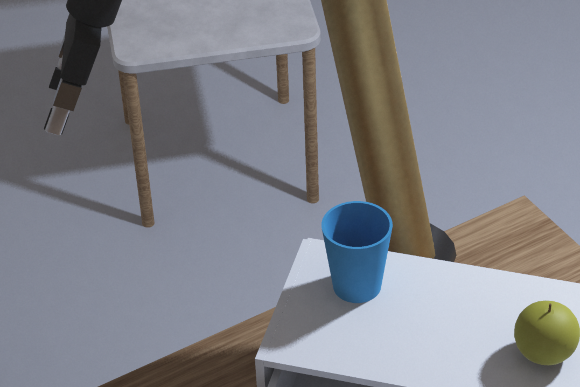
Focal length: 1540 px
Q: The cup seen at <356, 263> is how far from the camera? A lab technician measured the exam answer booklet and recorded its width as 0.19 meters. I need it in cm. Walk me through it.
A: True span: about 6.3 cm
Endpoints: (326, 251), (387, 251)
Span in pixels = 387 - 326 = 61 px
Distance = focal length * true span / span in pixels = 1540 * 6.3 / 61 = 159.0 cm
